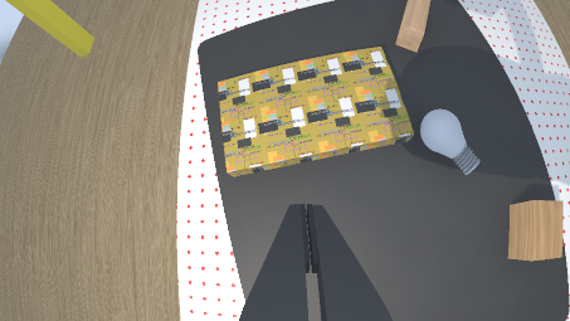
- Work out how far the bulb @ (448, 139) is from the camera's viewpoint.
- About 25.4 centimetres
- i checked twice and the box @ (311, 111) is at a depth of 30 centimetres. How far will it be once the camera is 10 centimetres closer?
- 20 centimetres
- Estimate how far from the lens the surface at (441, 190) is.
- About 27.9 centimetres
